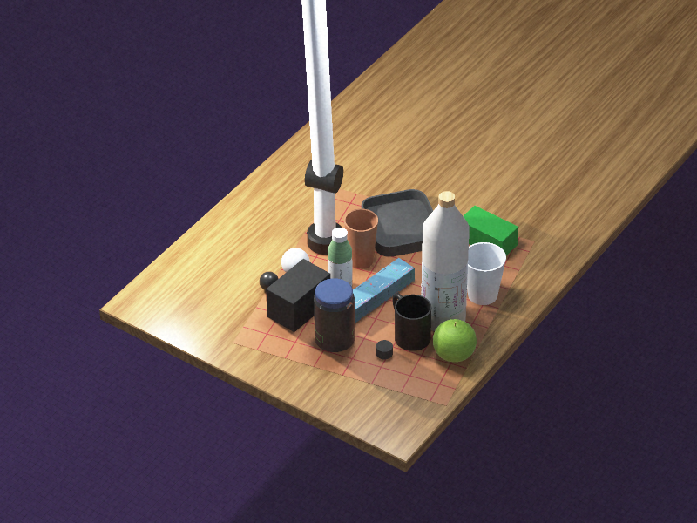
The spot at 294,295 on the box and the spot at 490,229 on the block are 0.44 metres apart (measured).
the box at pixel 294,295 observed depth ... 4.3 metres
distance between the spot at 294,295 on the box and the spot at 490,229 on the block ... 0.44 metres
